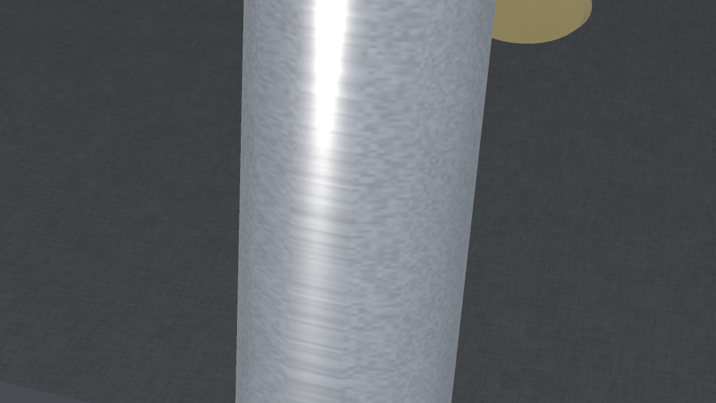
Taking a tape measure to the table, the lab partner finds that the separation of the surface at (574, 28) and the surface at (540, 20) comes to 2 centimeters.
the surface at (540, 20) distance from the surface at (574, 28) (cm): 2
